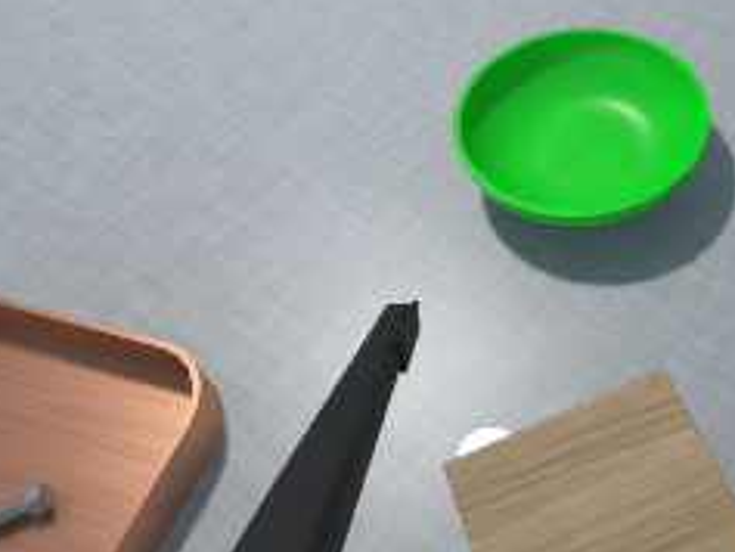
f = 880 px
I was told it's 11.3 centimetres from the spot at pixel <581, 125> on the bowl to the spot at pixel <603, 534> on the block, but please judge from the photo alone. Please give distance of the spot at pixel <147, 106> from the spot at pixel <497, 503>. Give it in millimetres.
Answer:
277 millimetres
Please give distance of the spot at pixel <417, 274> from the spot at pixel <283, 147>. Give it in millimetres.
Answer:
97 millimetres
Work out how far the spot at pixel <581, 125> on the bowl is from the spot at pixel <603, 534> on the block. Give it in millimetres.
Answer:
189 millimetres
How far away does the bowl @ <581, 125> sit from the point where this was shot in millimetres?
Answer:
364 millimetres
